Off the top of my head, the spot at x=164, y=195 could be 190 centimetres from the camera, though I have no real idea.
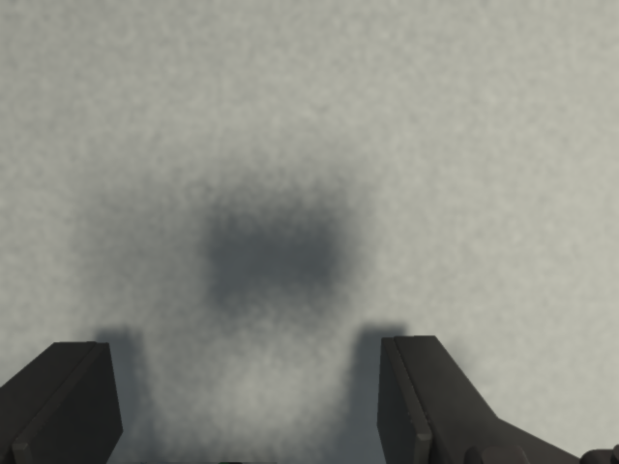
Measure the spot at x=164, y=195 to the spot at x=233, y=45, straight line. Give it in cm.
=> 3.2 cm
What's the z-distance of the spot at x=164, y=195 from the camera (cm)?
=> 8.5 cm
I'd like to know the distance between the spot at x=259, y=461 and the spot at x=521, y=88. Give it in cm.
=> 10.2 cm
